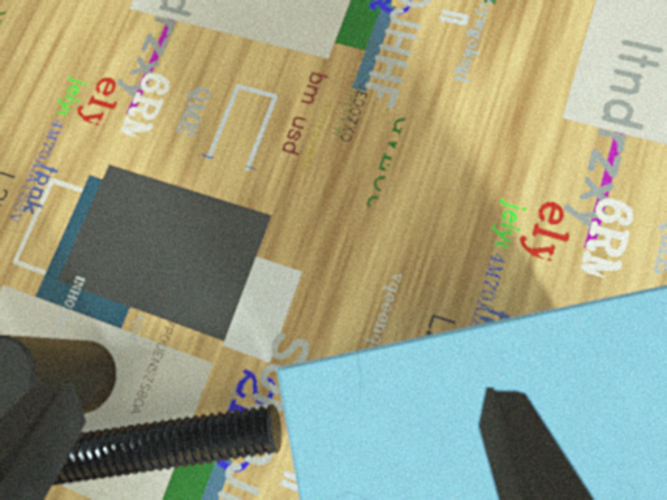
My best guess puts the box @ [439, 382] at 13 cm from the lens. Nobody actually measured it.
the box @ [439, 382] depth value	9.7 cm
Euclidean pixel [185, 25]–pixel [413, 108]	10.3 cm
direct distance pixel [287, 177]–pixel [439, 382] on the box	12 cm
